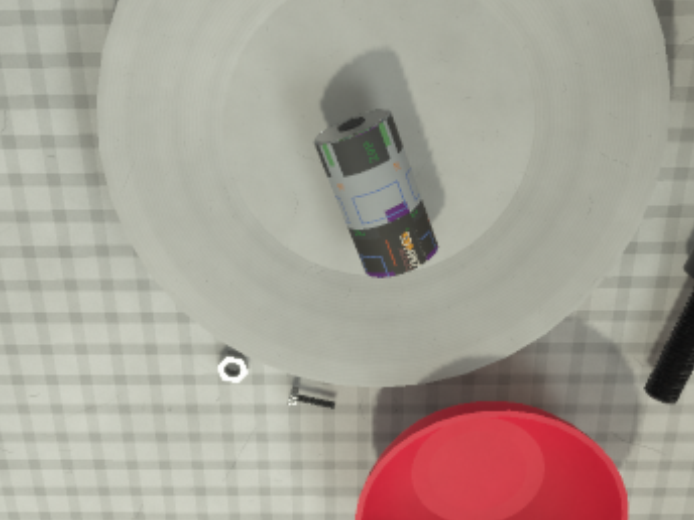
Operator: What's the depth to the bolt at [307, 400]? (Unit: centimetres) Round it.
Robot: 39
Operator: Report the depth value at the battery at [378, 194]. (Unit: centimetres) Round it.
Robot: 32
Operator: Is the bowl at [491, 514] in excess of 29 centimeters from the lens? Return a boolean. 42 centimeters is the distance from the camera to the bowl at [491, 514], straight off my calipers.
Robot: True.
